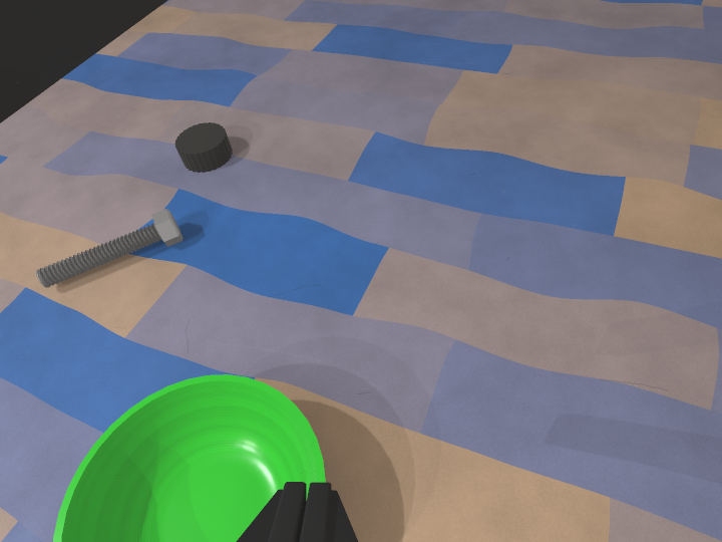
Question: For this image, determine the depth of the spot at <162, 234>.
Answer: About 29 centimetres

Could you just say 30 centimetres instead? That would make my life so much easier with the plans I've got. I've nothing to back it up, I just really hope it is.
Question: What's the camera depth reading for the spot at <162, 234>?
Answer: About 29 centimetres

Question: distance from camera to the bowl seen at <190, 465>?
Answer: About 21 centimetres

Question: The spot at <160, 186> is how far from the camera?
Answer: About 34 centimetres

